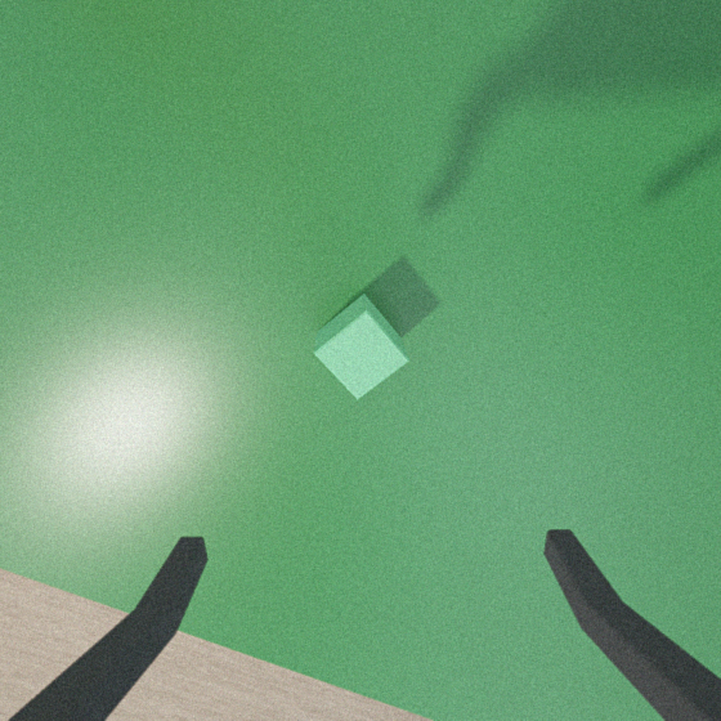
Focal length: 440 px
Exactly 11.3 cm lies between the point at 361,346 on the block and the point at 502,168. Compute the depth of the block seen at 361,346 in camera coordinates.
21.3 cm.
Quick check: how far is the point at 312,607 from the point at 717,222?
It comes to 35.5 cm.
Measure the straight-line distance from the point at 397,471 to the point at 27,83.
Straight line: 27.6 cm.
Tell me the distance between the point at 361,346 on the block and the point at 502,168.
The stated value is 11.3 cm.
